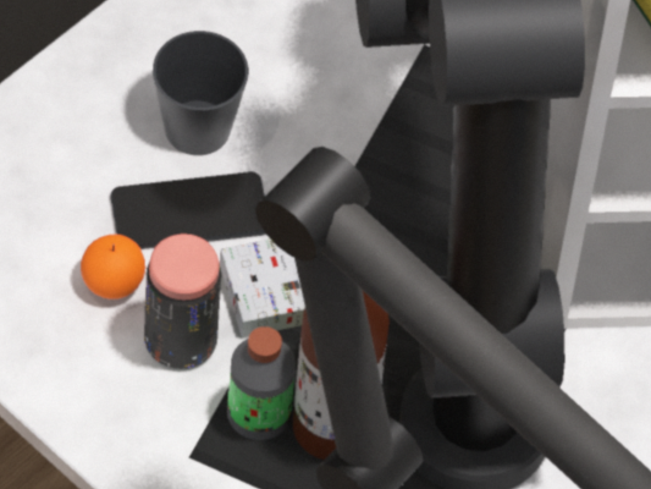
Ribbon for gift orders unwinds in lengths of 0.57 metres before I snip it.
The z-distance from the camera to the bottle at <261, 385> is 3.8 metres.
